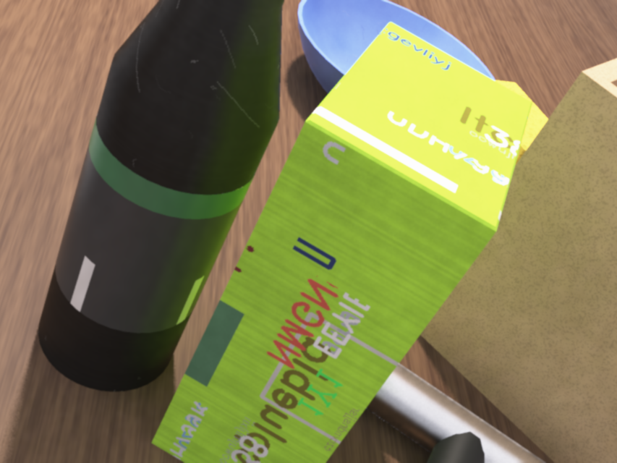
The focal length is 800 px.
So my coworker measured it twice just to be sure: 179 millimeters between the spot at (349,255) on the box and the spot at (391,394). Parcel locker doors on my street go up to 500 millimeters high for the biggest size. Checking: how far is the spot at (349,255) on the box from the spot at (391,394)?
Straight line: 179 millimeters.
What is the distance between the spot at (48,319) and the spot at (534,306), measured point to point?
It comes to 280 millimeters.
